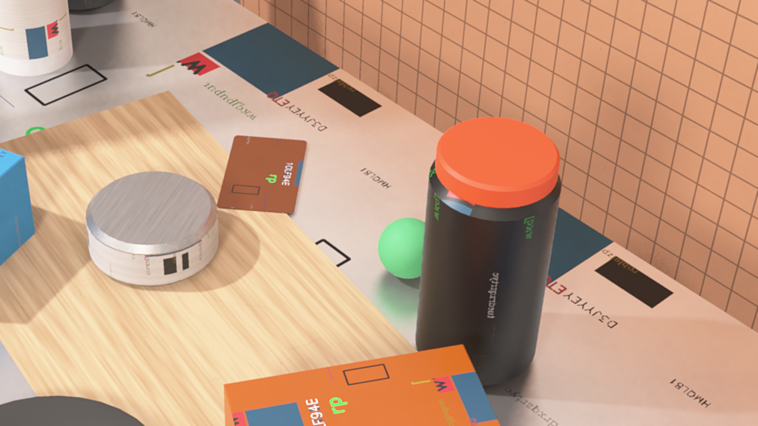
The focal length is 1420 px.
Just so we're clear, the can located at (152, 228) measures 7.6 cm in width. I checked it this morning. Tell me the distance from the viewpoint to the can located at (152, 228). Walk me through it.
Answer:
Physical size = 7.6 cm (your figure)
Endpoints: (87, 231), (217, 226)
Size in pixels = sqrt((217 - 87)^2 + (231 - 226)^2) = 130 px
Depth = focal length * physical size / size in pixels = 1420 * 7.6 / 130 = 83.0 cm
